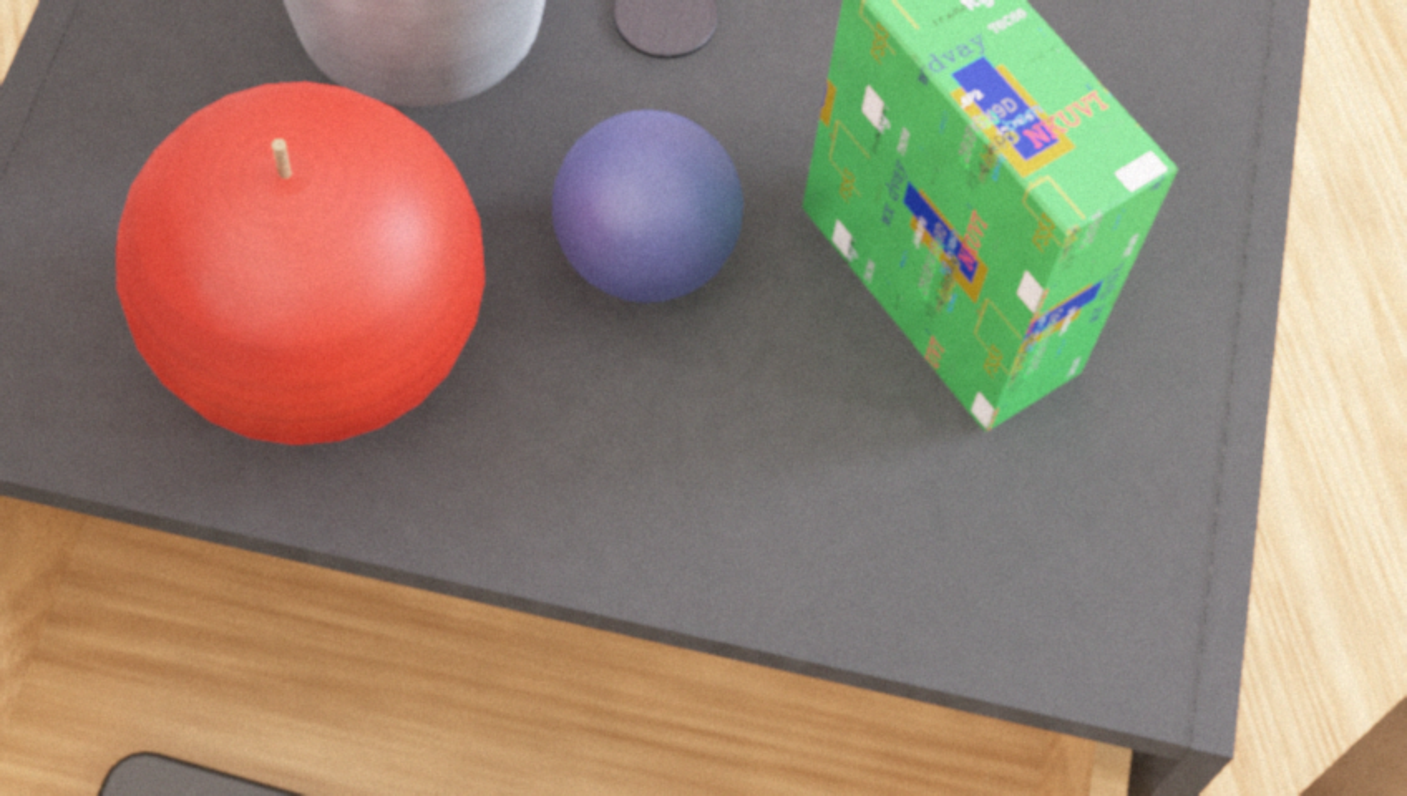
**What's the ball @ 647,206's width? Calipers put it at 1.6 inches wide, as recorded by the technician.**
1.6 inches

